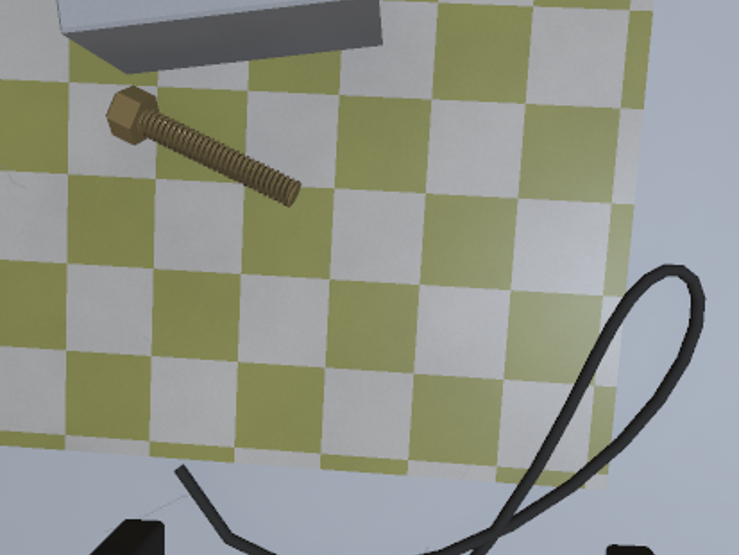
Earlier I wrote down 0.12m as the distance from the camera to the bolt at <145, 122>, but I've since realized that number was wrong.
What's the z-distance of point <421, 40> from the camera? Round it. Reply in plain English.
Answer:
0.17m or so.
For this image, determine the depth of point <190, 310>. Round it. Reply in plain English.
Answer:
Depth: 0.18m.
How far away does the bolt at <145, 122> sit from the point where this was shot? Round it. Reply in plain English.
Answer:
I'd estimate 0.16m.
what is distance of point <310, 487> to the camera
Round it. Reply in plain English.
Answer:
The camera is 0.18m from point <310, 487>.
